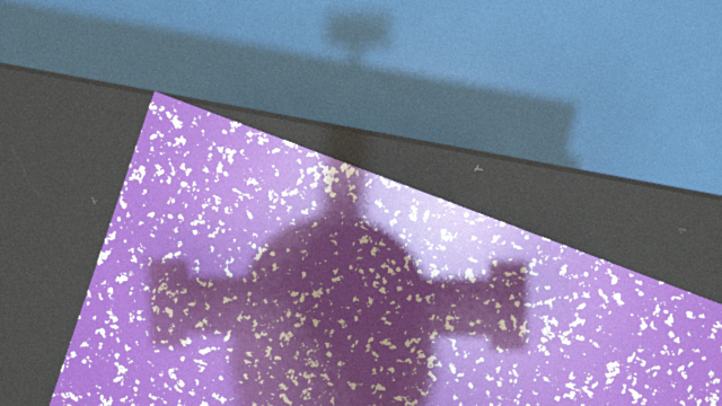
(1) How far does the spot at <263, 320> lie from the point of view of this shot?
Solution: 25.8 centimeters
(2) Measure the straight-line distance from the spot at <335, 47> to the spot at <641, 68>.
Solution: 49.3 centimeters
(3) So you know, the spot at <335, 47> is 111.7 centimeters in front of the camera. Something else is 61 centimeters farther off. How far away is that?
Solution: 172.7 centimeters
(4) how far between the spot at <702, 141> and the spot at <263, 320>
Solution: 103.7 centimeters
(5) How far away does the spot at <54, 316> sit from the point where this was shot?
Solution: 26.4 centimeters
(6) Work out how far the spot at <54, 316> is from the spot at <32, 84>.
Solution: 8.9 centimeters
